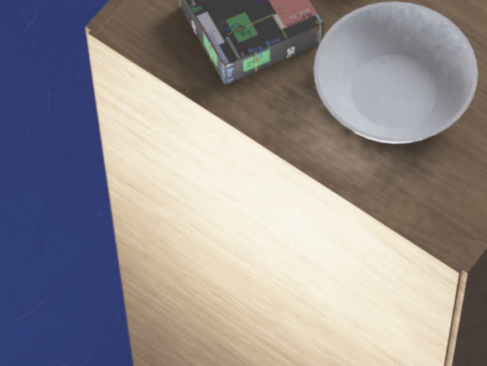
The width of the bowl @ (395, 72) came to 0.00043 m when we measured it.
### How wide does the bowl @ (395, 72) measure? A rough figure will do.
That 0.00043 m doesn't fit this picture. I'd estimate 0.1 m.

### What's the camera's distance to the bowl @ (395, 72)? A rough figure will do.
1.6 m

